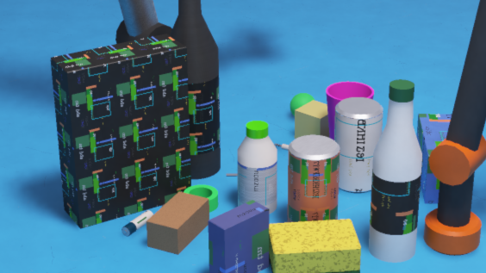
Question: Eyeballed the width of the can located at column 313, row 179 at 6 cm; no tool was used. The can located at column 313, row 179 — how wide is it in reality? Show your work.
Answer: Distance from the camera ≈ 135.9 cm
Edge pixels: (288, 178), (338, 178)
Apparent span = 338 - 288 = 50 px
Focal length ≈ 1070 px
Actual span = distance from the camera × apparent span / focal length = 135.9 × 50 / 1070 = 6.4 cm
